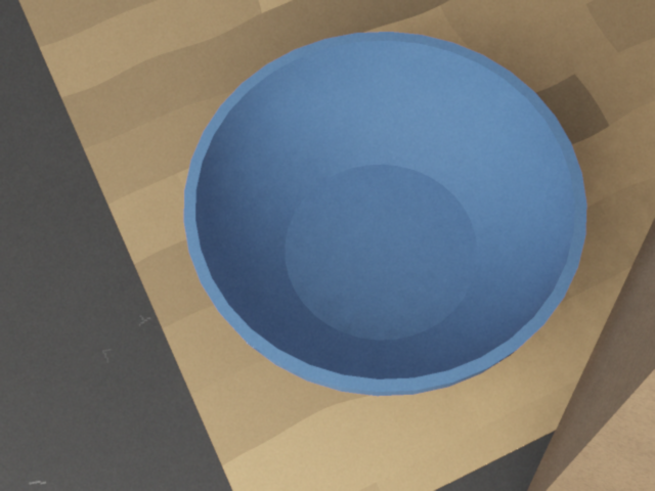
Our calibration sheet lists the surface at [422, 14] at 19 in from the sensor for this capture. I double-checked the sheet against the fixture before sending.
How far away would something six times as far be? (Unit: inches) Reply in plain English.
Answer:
That comes to 114 in.
